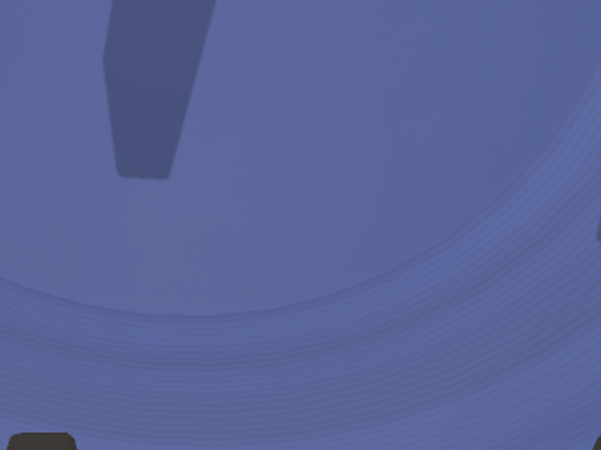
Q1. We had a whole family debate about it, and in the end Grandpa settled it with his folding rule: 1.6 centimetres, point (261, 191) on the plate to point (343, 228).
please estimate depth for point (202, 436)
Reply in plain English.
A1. 16.2 centimetres from the camera.

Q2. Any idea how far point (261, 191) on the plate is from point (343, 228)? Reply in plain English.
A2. Straight line: 1.6 centimetres.

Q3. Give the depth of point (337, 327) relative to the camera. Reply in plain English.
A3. The camera is 15.1 centimetres from point (337, 327).

